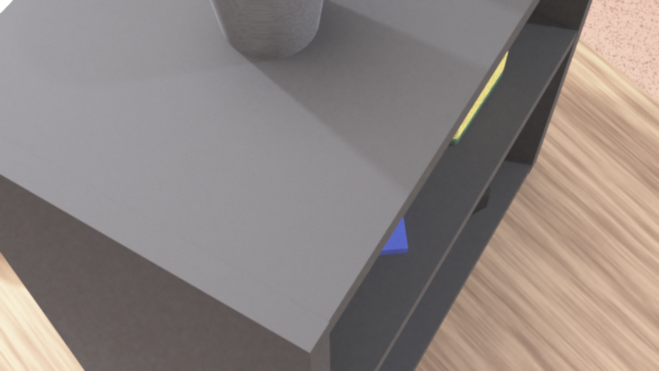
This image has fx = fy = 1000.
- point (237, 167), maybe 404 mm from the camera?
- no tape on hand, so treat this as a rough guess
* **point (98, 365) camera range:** 685 mm
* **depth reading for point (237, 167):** 423 mm
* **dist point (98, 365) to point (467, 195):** 279 mm
